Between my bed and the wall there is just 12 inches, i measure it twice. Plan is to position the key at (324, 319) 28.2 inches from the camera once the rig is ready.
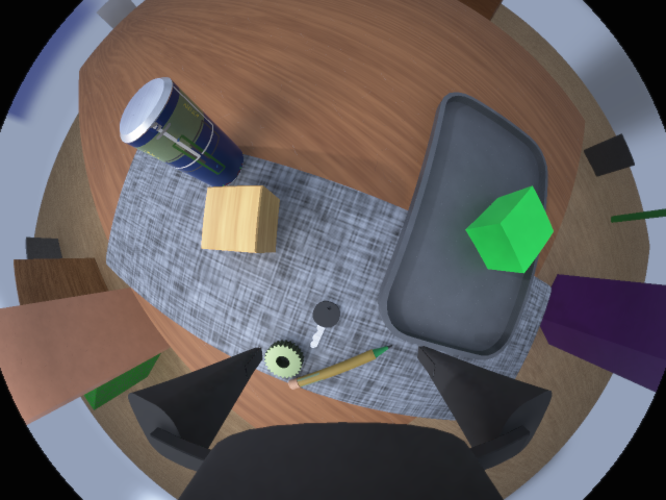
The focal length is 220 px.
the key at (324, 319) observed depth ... 8.1 inches
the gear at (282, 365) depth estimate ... 8 inches
